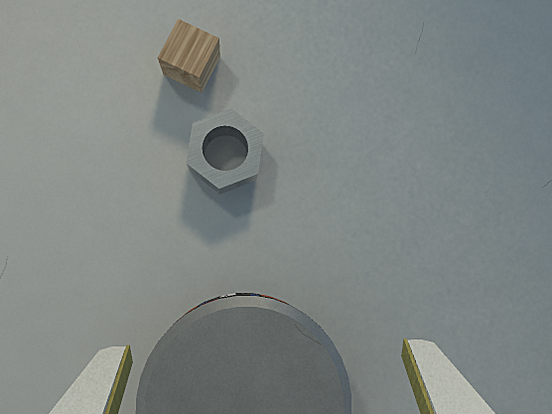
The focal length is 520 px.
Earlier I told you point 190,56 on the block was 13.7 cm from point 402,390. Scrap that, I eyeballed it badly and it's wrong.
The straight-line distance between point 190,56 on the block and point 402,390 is 18 cm.
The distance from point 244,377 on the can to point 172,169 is 10.1 cm.
